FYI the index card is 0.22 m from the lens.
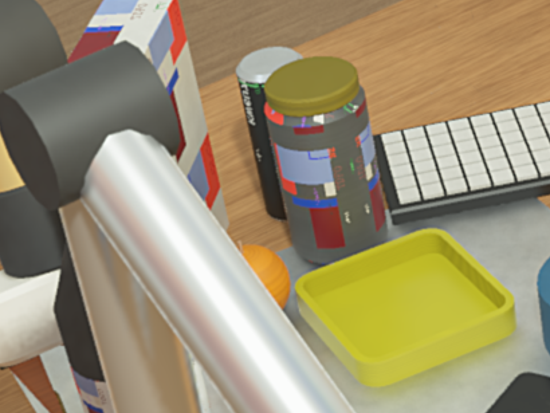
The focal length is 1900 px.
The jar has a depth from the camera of 1.4 m.
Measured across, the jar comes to 0.07 m.
